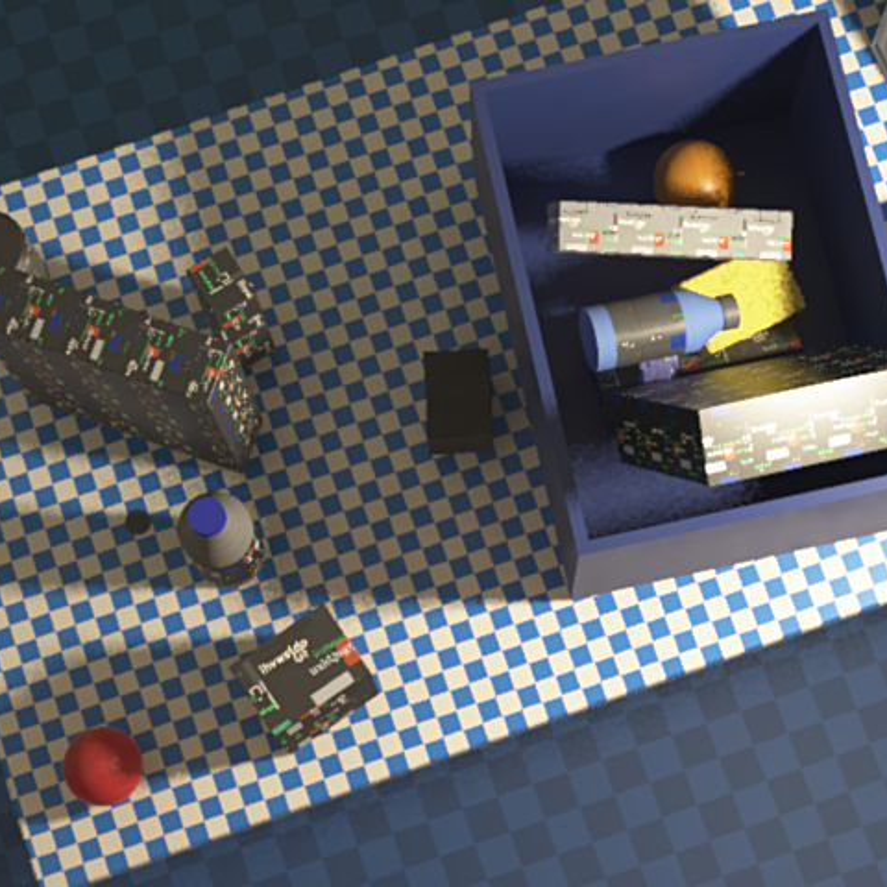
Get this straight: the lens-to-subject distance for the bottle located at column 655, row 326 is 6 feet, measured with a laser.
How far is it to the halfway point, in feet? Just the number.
3
